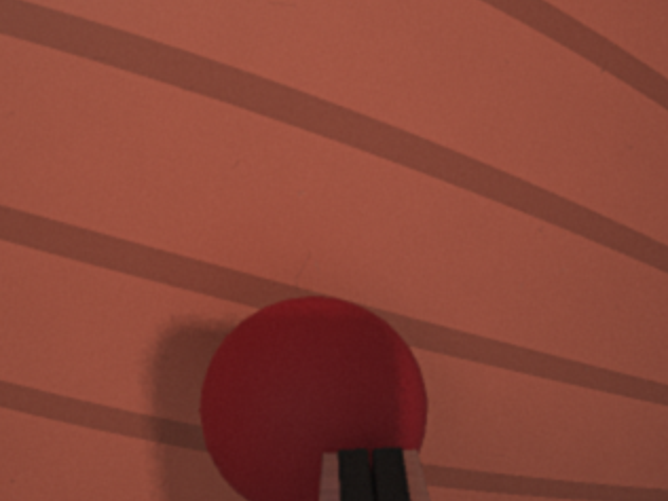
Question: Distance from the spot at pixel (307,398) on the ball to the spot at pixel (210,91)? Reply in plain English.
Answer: ~7.7 cm

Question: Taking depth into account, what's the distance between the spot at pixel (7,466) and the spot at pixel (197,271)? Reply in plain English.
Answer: Straight line: 8.6 cm.

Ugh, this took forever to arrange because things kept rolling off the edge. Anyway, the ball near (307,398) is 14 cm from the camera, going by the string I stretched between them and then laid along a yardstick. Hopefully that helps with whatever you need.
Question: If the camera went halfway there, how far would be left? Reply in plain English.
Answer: Going by the figure you gave, it's 7 cm.

